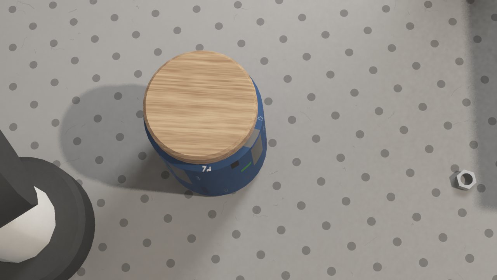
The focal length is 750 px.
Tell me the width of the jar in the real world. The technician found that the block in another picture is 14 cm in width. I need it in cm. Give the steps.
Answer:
Depth ≈ 46.9 cm
Opposite edges: (160, 156), (257, 87)
Size in the image = √((257 − 160)² + (156 − 87)²) = 119 px
Actual size = depth × size in the image / focal length = 46.9 × 119 / 750 = 7.4 cm
